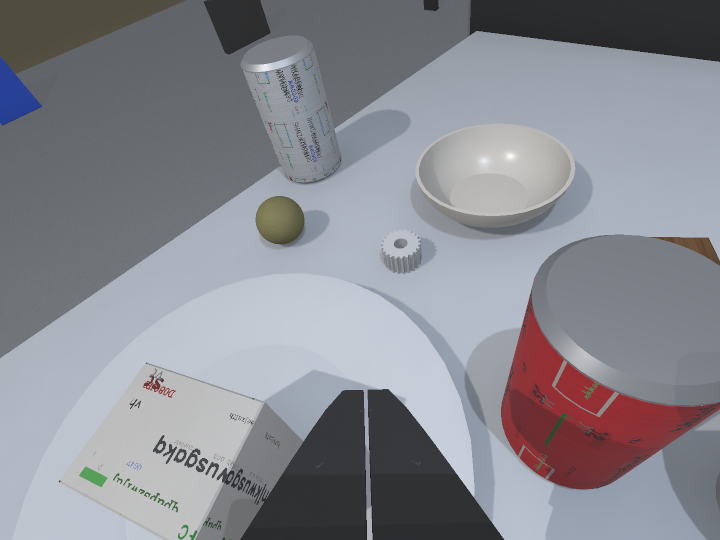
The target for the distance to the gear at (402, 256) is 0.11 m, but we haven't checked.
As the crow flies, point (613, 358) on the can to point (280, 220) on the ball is 0.26 m.
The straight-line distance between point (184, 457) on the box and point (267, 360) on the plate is 0.124 m.
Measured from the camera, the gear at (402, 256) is 0.291 m away.
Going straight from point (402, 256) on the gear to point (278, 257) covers 0.117 m.
